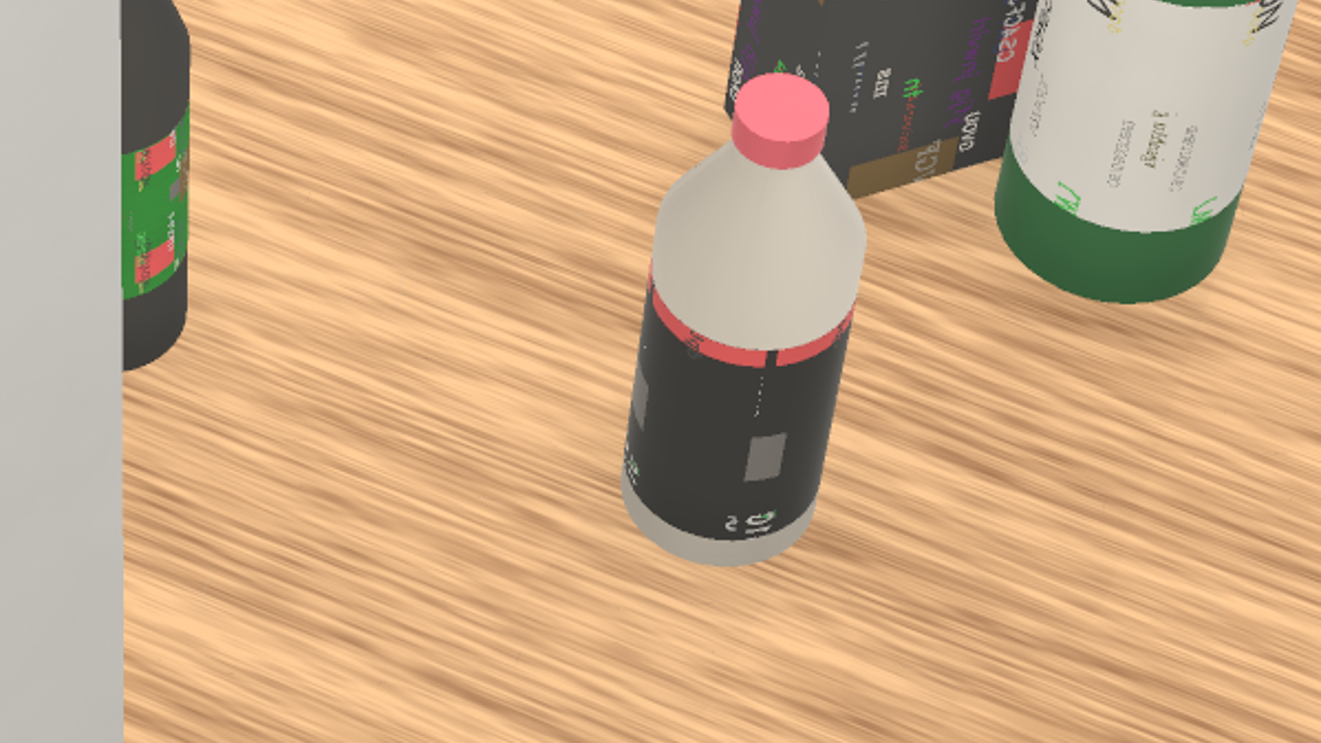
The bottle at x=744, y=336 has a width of 0.2 feet.
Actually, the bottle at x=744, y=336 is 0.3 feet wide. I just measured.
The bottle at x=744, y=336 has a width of 0.3 feet.
